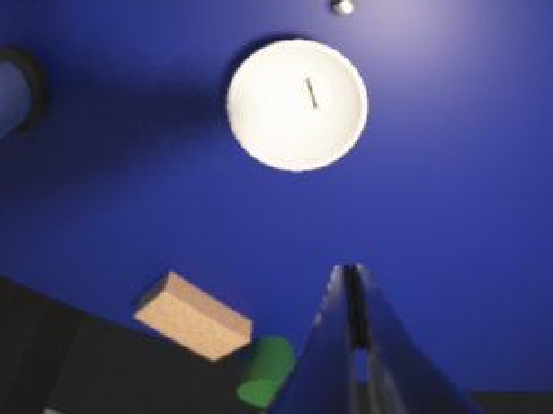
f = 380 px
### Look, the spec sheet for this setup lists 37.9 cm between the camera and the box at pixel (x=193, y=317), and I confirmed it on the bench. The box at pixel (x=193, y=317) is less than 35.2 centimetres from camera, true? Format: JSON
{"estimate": false}

